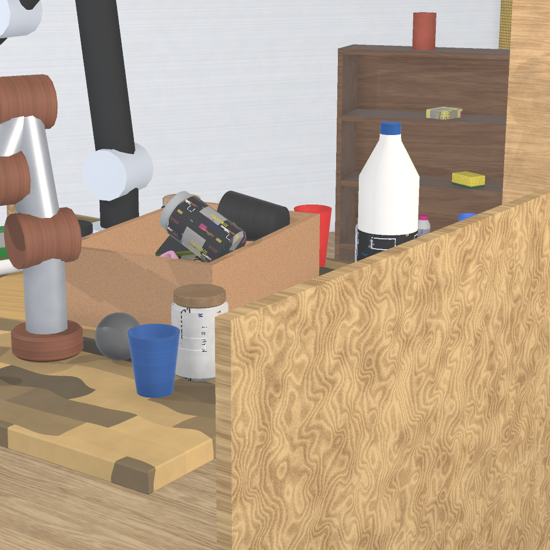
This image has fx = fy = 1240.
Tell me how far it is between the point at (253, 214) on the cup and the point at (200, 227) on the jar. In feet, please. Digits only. 0.6
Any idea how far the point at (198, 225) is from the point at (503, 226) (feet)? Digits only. 1.5
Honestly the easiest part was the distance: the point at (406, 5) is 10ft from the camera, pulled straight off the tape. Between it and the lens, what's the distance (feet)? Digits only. 10
